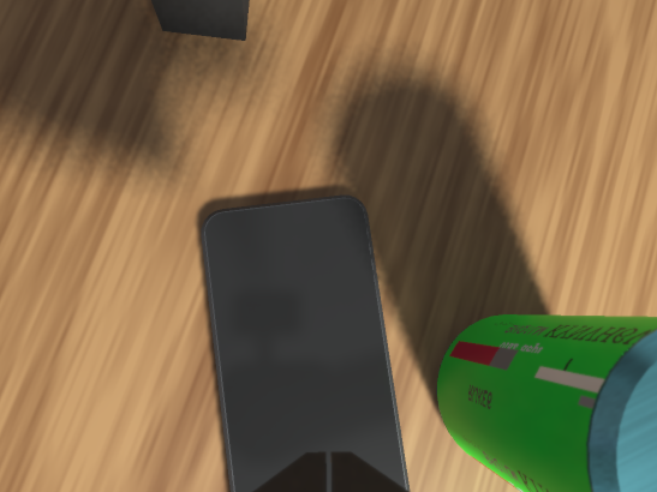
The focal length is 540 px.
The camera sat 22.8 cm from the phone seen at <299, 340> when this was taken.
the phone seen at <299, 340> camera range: 22.8 cm
